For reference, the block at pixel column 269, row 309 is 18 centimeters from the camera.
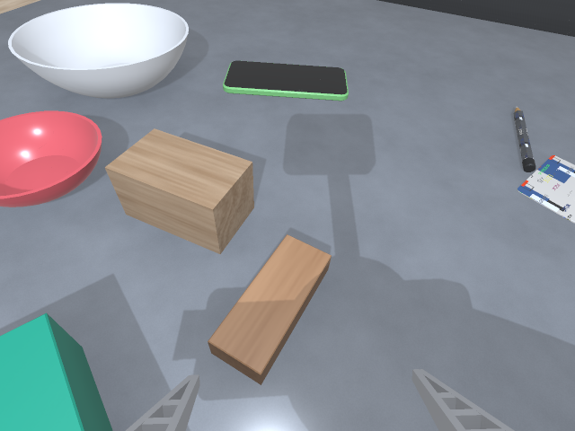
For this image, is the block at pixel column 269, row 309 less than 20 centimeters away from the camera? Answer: yes
